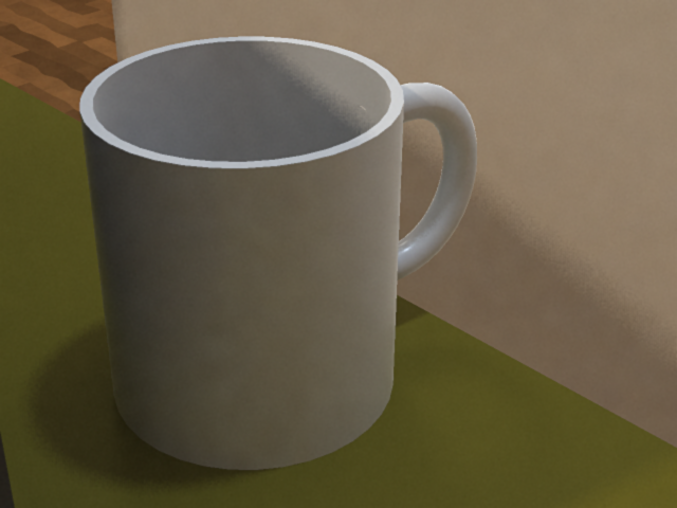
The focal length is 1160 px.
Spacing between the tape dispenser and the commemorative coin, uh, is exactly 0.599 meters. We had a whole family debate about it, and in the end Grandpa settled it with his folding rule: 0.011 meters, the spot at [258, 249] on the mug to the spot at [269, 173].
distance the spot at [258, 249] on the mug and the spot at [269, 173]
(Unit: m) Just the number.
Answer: 0.011
